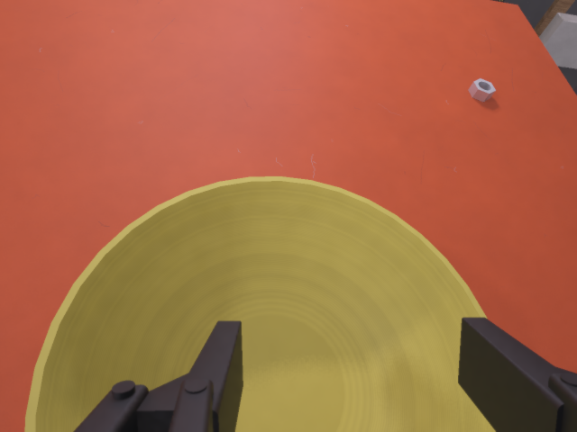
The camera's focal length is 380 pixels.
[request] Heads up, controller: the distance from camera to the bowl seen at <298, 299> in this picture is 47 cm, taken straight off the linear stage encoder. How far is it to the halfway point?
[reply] 23.5 cm
